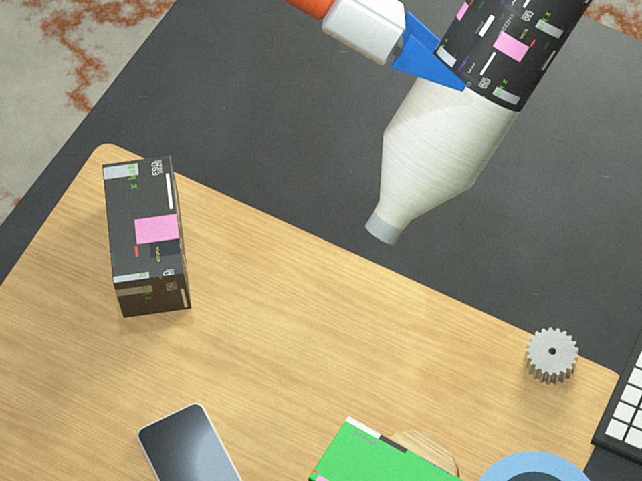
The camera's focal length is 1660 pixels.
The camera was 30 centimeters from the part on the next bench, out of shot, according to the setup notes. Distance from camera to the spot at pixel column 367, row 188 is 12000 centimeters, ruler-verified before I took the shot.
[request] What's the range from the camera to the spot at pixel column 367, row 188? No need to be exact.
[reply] Roughly 168 centimeters. The 12000 centimeters figure must have the wrong number or unit.
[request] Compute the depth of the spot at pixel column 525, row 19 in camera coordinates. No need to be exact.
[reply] ~133 centimeters
